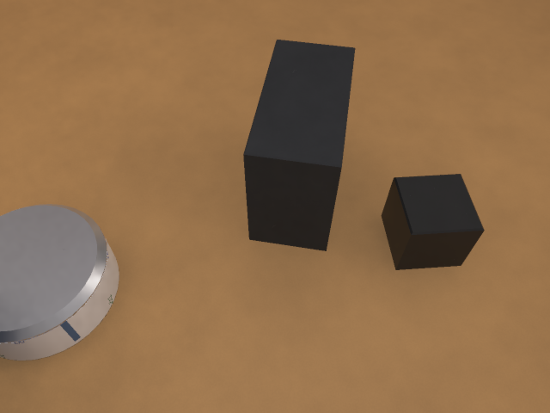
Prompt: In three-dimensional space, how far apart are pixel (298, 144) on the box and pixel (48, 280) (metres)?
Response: 0.149

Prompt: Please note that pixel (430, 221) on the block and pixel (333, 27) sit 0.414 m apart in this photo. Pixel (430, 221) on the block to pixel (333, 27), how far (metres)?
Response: 0.414

